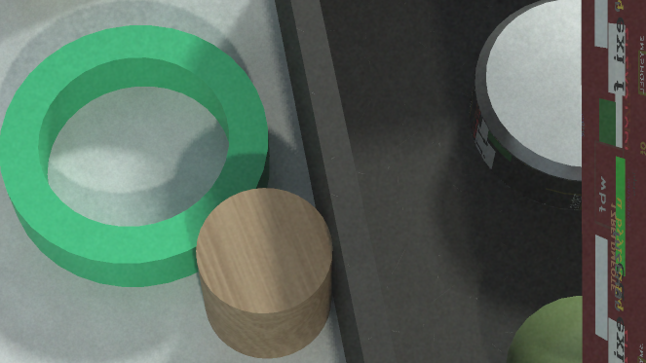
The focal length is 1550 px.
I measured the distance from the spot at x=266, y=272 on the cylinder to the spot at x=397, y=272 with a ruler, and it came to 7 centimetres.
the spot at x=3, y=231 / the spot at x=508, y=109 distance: 20.7 centimetres.
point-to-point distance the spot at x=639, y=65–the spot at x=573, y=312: 15.1 centimetres.
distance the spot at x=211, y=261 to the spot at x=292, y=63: 10.1 centimetres.
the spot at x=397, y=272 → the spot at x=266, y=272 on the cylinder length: 7 centimetres.
